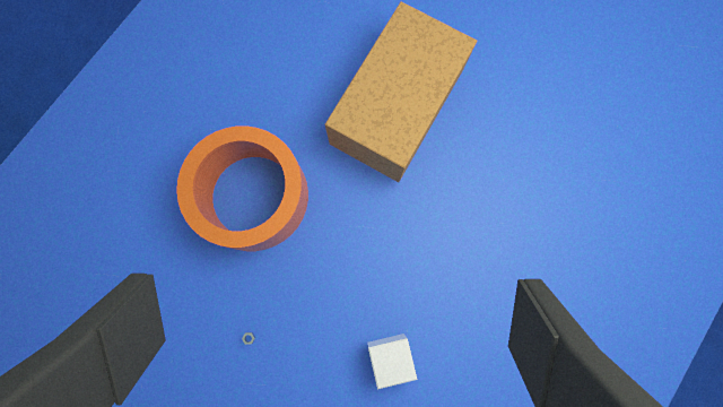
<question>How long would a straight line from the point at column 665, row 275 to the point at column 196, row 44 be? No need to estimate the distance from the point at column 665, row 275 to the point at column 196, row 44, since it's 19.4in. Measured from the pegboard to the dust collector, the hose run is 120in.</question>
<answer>19.4in</answer>
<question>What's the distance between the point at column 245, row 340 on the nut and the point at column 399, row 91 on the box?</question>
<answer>9.9in</answer>
